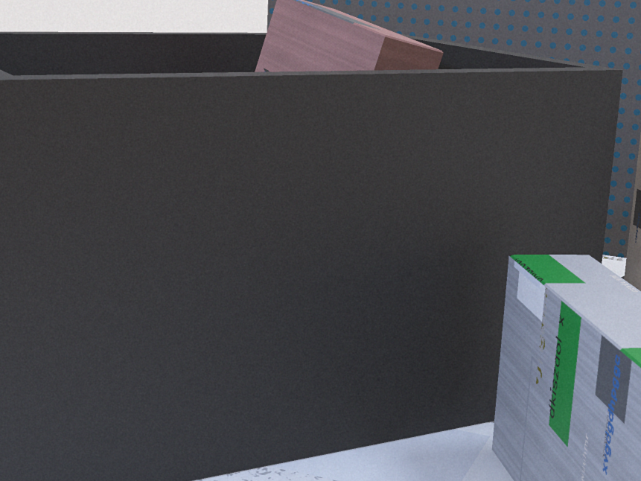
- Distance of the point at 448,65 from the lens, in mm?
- 645 millimeters.
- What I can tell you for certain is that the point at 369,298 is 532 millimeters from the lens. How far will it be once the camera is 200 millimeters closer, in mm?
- 332 millimeters.
